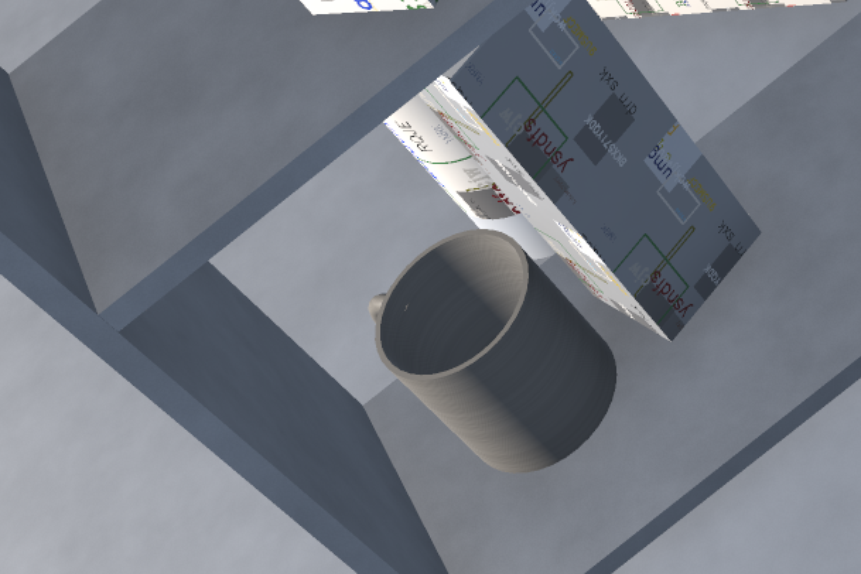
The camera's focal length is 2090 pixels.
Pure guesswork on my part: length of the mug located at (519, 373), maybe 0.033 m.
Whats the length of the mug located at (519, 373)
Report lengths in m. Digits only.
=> 0.125
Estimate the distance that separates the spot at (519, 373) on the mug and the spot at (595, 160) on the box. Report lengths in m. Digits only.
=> 0.111
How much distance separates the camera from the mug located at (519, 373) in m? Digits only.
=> 1.015
